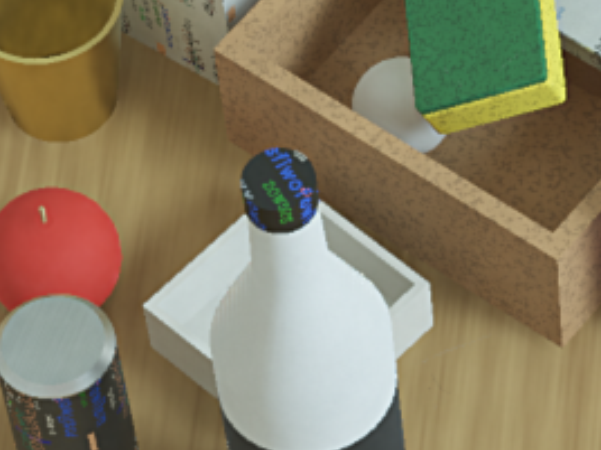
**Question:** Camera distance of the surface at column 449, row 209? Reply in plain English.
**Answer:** The depth at the surface at column 449, row 209 is 2.1 m.

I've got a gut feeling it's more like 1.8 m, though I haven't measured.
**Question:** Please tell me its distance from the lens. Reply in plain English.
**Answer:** The depth of the surface at column 449, row 209 is 2.1 m.

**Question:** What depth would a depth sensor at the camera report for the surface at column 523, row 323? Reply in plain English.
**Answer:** The camera is separated from the surface at column 523, row 323 by 2.1 m.

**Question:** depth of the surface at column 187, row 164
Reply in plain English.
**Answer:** The surface at column 187, row 164 has a depth from the camera of 2.2 m.

